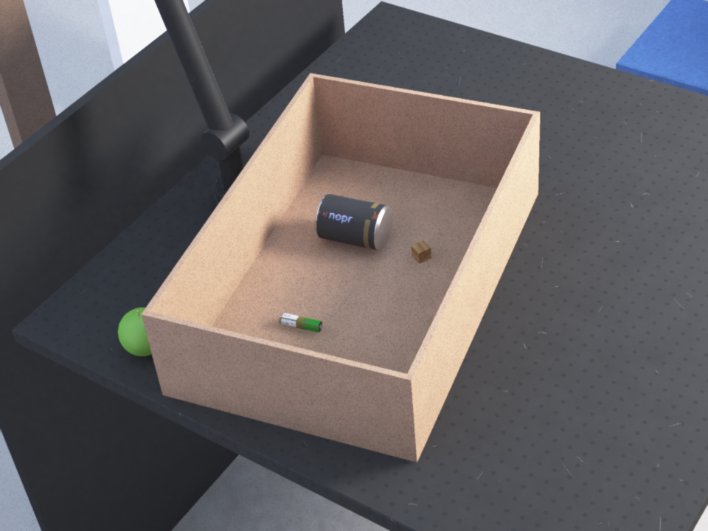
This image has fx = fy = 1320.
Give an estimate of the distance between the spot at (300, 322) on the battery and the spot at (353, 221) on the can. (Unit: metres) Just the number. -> 0.2
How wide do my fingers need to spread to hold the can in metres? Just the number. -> 0.07
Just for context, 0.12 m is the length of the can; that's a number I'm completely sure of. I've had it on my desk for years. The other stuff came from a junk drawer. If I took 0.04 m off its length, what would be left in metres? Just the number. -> 0.08
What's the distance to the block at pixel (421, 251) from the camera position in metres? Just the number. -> 2.04
